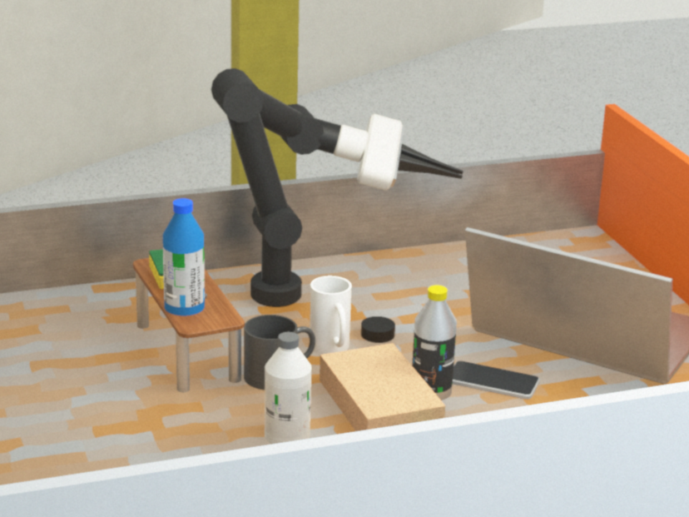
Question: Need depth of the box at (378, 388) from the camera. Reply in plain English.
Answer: The camera is 2.33 m from the box at (378, 388).

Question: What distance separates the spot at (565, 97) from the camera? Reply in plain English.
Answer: Close to 6.43 m.

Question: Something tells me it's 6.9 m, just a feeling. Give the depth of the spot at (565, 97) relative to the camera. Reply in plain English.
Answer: It's 6.43 m away.

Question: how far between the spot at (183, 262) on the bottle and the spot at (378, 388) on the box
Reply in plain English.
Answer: Somewhere around 0.36 m.

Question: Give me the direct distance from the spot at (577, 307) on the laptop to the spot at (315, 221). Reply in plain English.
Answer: Looks like 0.59 m.

